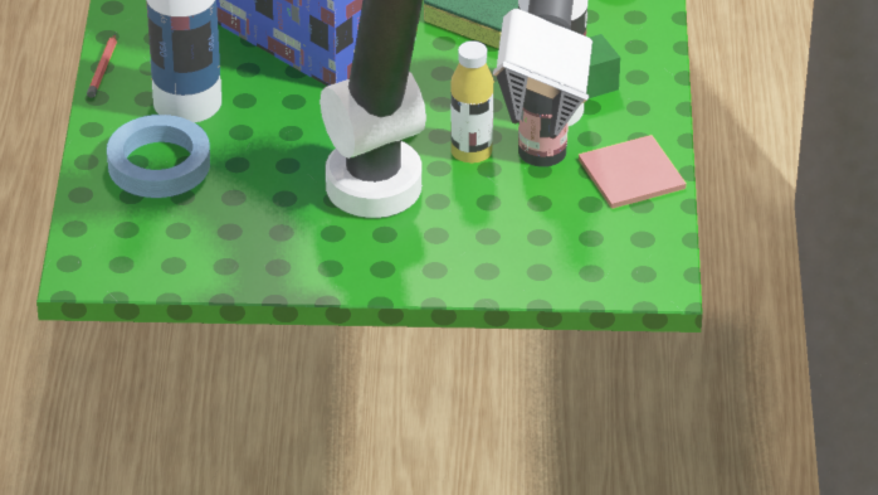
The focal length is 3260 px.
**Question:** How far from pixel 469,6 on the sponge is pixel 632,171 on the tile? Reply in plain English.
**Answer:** Looks like 32 cm.

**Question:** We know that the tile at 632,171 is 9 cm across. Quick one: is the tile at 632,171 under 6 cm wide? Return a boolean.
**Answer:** false

